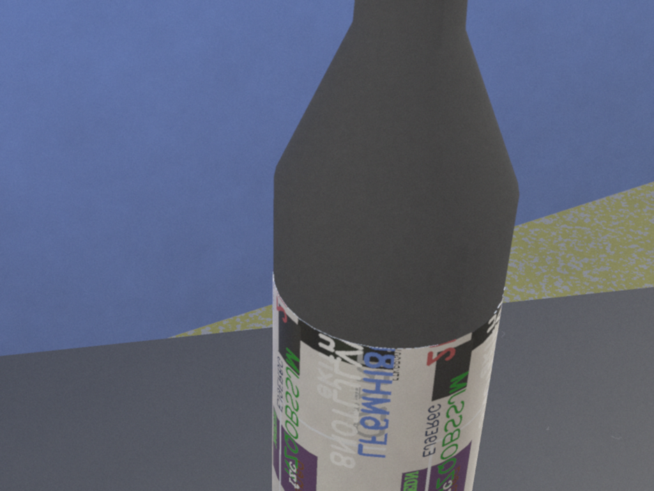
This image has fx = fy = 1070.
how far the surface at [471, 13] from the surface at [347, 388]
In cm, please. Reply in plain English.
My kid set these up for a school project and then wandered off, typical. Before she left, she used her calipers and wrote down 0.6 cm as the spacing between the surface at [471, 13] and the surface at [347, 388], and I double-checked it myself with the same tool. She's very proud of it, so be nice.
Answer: That 0.6 cm doesn't fit this picture. I'd estimate 64.1 cm.
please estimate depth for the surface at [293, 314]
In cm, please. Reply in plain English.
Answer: I'd estimate 33.3 cm.
